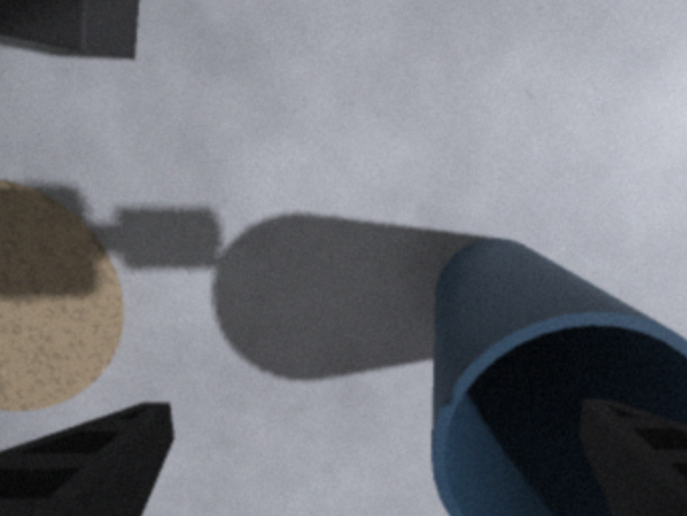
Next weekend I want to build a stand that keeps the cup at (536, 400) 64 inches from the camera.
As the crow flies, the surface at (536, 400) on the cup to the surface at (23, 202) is 8.2 inches.
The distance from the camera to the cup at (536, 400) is 7.5 inches.
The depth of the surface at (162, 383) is 9.7 inches.
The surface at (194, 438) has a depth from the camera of 10 inches.
